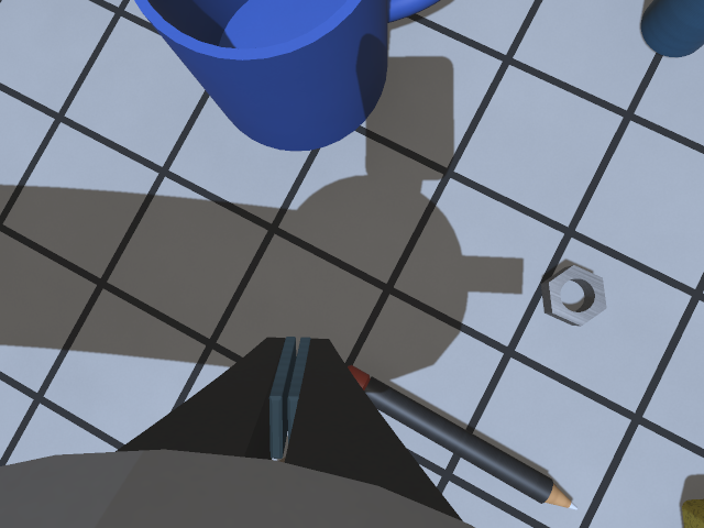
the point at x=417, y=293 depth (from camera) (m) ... 0.205
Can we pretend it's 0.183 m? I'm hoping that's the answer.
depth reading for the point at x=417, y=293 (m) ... 0.205
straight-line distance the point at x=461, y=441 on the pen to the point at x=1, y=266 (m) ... 0.196
